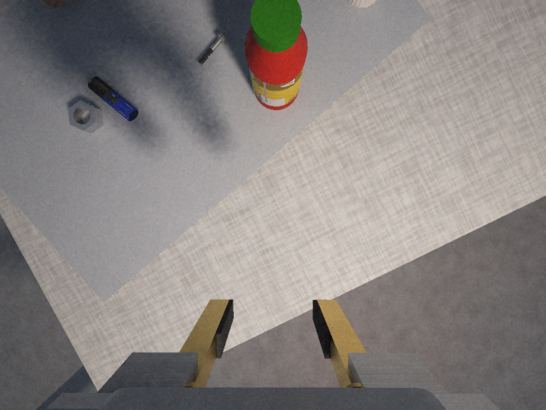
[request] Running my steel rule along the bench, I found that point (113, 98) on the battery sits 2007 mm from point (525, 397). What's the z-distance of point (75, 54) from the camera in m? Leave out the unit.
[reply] 0.351
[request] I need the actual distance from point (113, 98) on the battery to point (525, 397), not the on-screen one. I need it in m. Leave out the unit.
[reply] 2.007
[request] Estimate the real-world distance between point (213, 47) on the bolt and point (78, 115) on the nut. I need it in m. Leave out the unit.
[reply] 0.172
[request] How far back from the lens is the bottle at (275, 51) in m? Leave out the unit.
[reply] 0.219
